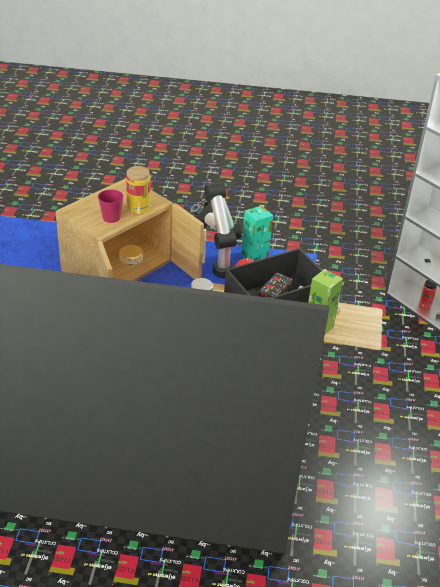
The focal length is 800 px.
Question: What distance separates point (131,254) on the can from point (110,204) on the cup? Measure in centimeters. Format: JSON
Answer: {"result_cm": 30}

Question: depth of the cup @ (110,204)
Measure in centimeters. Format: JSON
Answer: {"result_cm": 261}

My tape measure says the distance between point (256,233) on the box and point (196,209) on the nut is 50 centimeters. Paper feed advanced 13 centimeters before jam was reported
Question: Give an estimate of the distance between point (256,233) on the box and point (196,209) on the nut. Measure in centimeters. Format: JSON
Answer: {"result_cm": 50}

